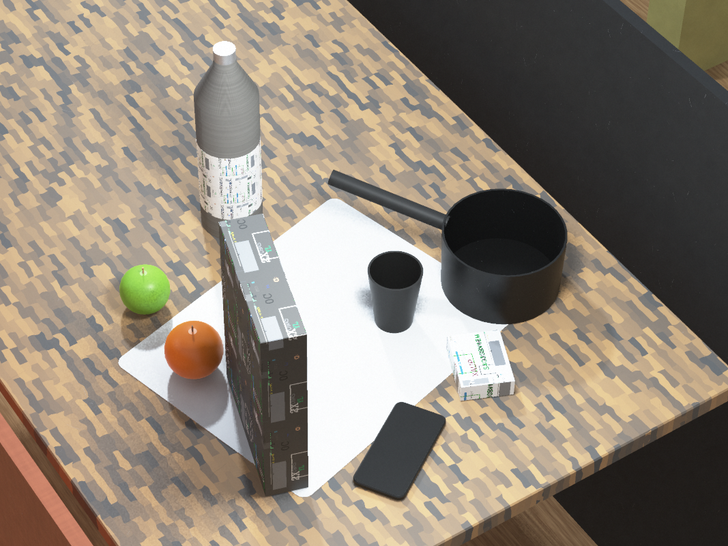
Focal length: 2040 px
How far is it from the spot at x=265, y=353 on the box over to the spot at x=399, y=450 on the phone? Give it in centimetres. 31 cm
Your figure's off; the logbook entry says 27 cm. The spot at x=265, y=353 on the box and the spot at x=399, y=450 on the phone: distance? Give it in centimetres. 27 cm
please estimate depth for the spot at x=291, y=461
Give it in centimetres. 217 cm
